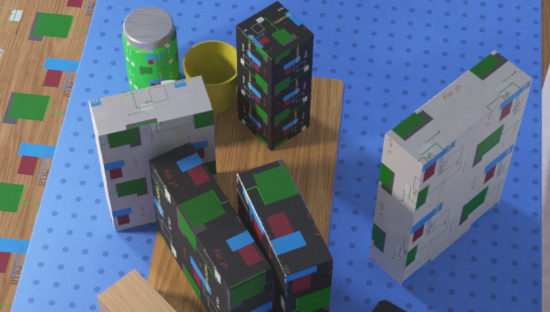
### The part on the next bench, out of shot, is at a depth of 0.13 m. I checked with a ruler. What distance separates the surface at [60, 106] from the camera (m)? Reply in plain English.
The camera depth at the surface at [60, 106] is 2.86 m.

